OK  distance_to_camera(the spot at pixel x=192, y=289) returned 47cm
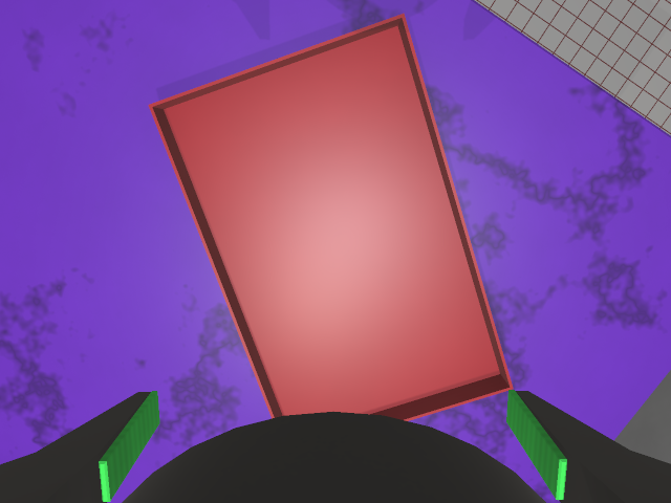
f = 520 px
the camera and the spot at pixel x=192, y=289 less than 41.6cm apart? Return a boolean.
false
